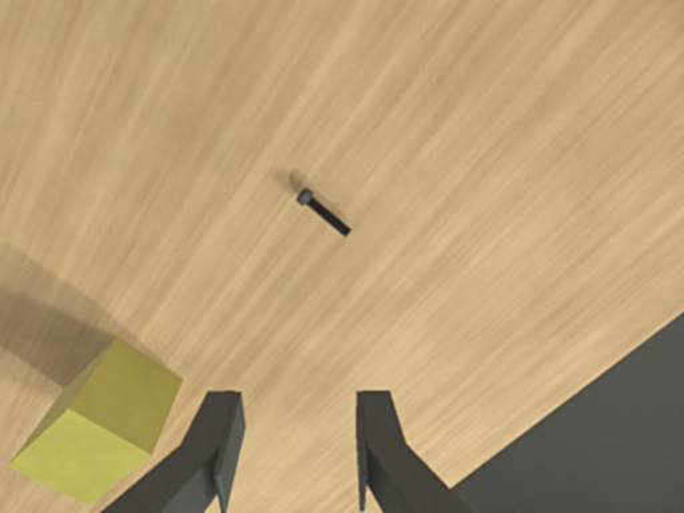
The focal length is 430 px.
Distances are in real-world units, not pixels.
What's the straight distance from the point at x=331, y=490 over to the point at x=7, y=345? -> 209 millimeters
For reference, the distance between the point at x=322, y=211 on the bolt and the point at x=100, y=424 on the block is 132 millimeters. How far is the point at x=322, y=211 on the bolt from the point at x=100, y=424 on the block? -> 132 millimeters
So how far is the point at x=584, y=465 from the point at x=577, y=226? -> 1980 millimeters
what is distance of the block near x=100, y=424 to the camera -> 186 millimeters
